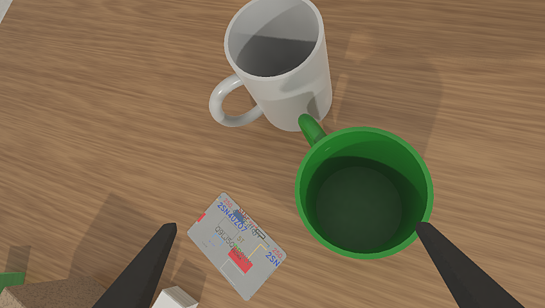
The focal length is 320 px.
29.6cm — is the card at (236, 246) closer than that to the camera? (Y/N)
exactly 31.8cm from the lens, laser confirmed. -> N
